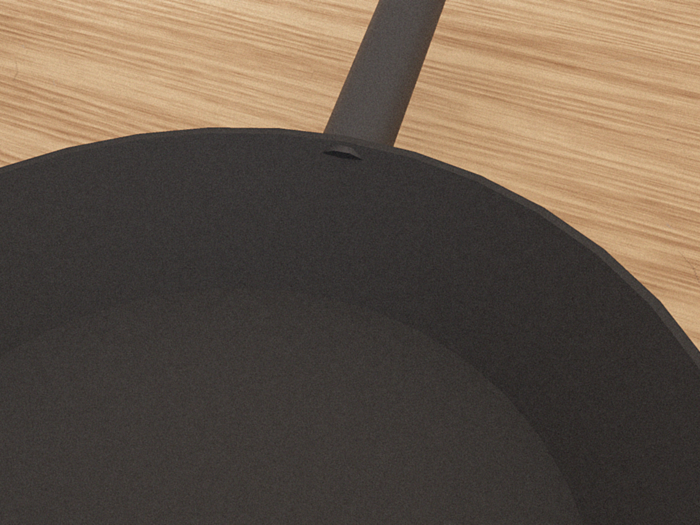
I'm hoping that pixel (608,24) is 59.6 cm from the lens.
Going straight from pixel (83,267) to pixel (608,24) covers 25.5 cm.
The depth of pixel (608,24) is 40.5 cm.
